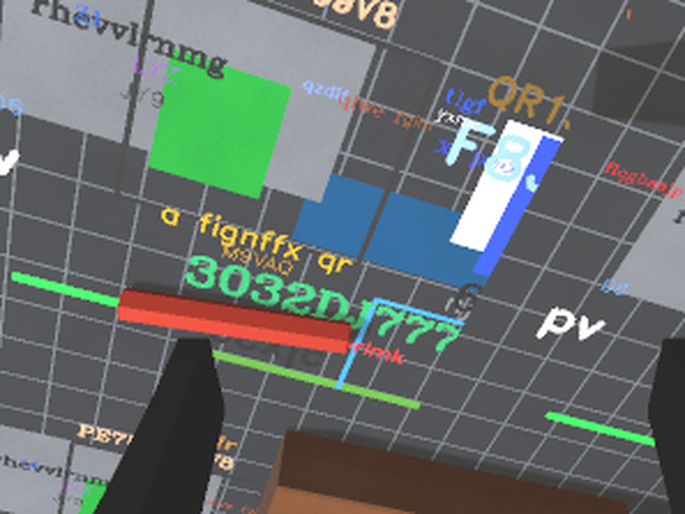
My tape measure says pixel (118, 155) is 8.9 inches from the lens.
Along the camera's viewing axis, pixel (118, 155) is 8.9 inches out.
